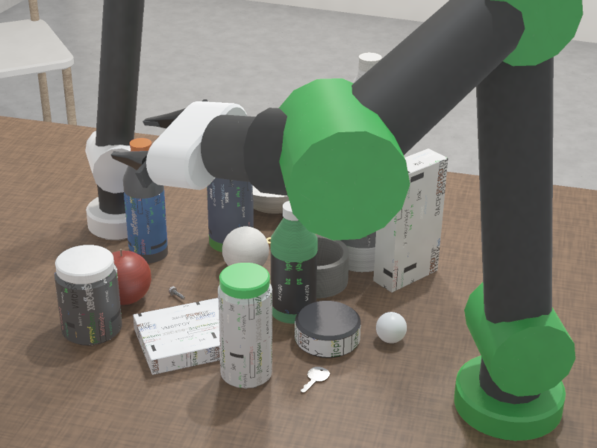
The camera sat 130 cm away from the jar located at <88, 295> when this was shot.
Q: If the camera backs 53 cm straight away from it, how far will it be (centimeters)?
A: 183 cm
